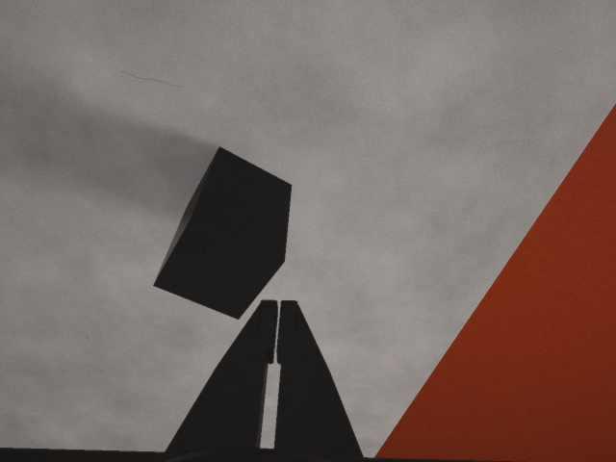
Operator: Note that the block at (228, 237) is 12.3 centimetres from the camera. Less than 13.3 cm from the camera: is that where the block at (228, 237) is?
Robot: yes
